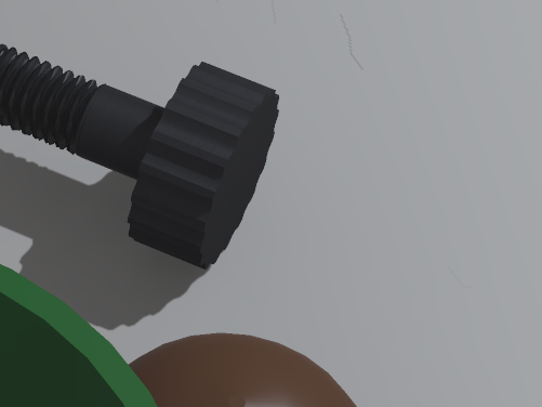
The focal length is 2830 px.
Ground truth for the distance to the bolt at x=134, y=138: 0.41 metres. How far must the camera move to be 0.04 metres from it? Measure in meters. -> 0.37 metres.
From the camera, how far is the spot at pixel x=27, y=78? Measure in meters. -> Around 0.415 metres.
